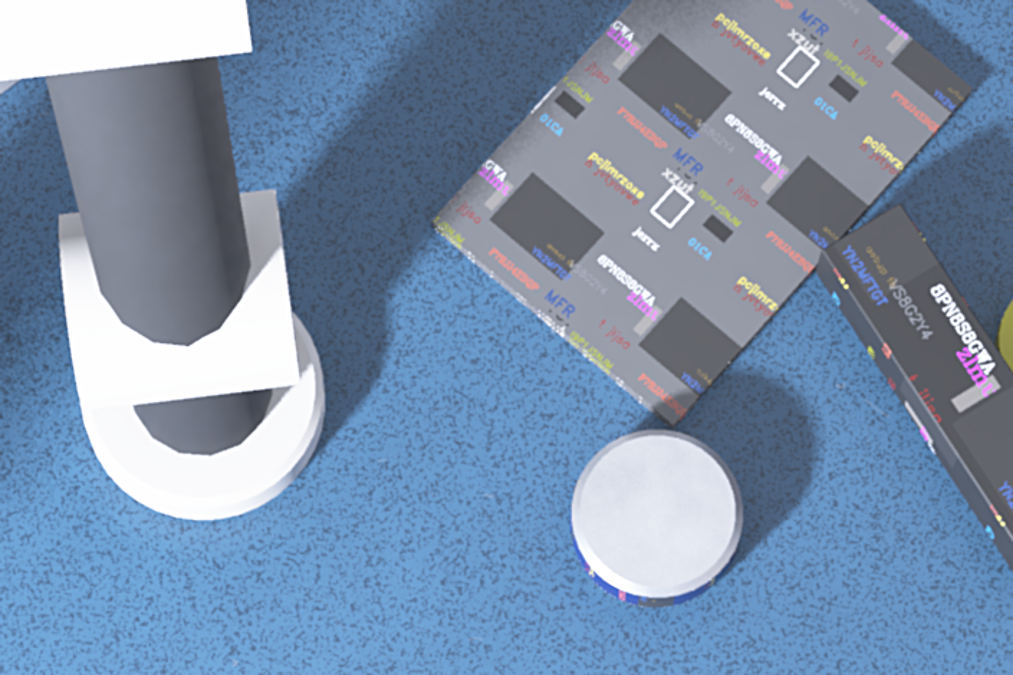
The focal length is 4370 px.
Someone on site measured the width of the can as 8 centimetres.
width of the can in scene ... 8 centimetres
